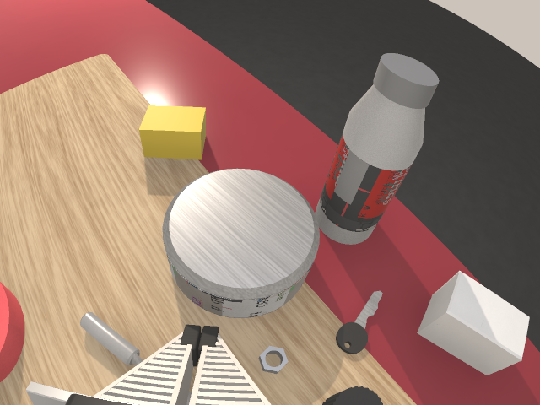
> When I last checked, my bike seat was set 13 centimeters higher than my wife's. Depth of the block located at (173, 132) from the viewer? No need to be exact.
23 centimeters
